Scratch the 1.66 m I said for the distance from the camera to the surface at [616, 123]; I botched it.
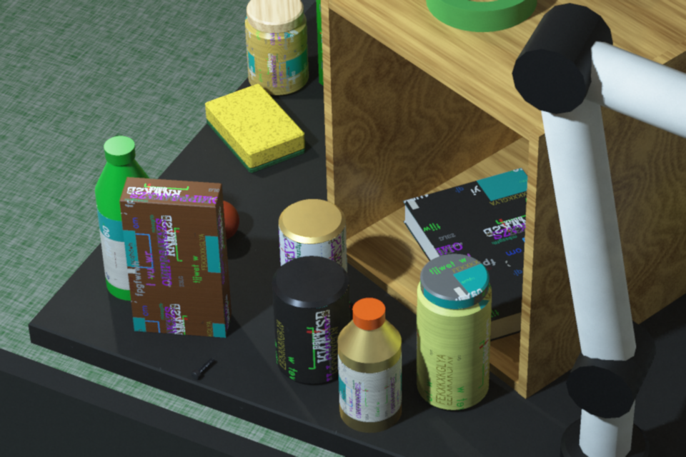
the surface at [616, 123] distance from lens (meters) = 1.98
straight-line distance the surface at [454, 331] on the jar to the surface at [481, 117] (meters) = 0.37
